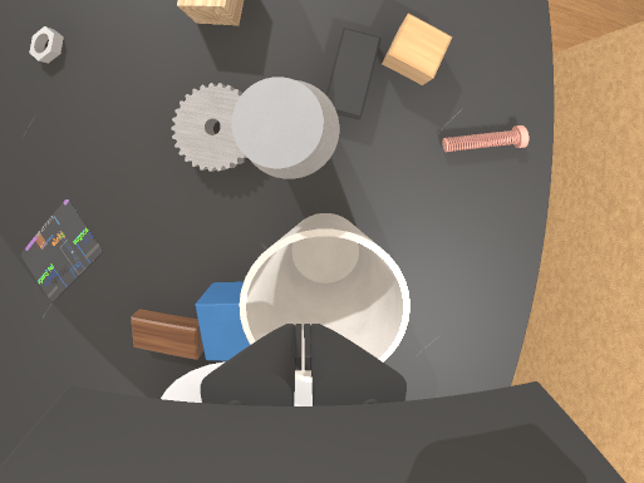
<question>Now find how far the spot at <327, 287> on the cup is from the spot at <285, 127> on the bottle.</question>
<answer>6.2 inches.</answer>
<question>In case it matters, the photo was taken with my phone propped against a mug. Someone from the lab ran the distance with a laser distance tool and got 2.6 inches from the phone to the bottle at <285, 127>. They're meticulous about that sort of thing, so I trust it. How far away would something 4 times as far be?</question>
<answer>10.4 inches.</answer>
